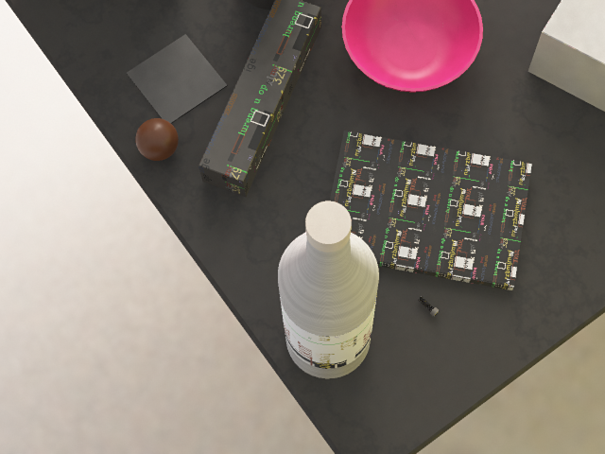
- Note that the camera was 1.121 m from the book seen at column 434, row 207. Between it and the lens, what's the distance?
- 1.121 m
